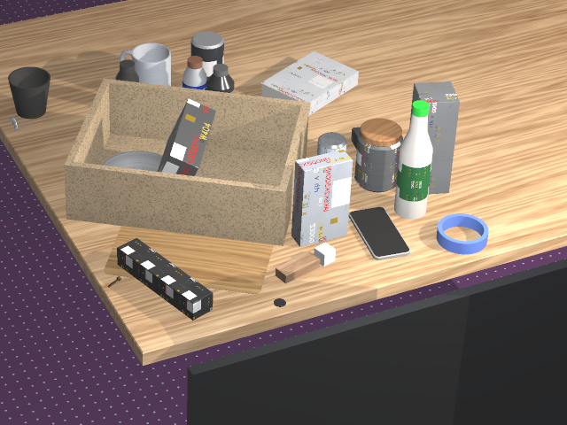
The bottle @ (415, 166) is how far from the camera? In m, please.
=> 3.09 m
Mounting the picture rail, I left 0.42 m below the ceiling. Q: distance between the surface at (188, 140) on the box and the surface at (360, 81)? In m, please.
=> 0.58 m
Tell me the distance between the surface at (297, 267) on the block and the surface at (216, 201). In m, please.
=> 0.19 m
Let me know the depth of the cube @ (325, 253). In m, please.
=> 3.02 m
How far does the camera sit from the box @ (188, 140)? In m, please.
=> 3.08 m
